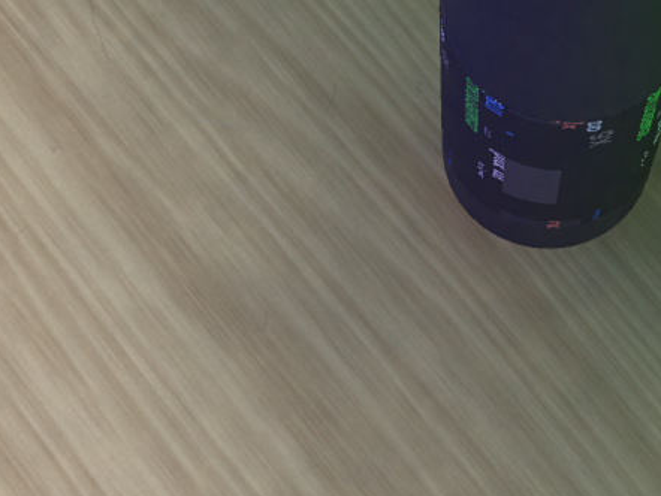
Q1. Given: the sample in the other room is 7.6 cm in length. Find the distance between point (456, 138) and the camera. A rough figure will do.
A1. 36 cm from the camera.

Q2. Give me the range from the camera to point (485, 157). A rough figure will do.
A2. 35 cm from the camera.

